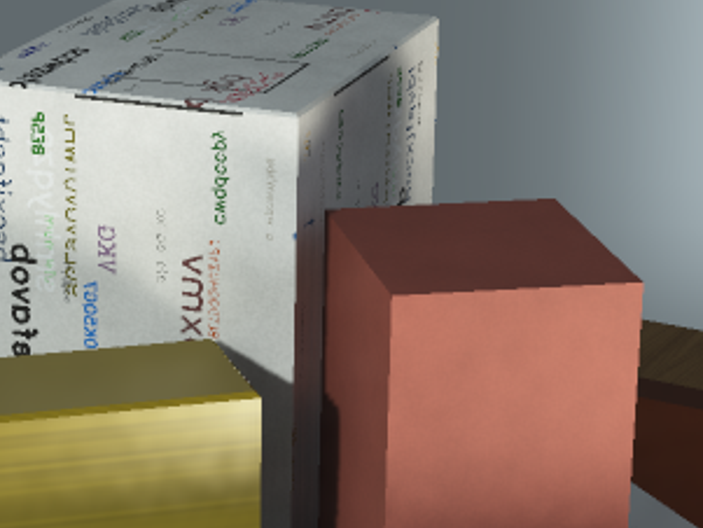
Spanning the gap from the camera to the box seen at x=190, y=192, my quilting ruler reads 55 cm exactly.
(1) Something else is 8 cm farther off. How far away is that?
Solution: 63 cm
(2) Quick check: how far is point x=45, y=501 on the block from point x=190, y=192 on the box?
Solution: Approximately 7.3 cm
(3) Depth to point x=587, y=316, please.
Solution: Approximately 51.8 cm
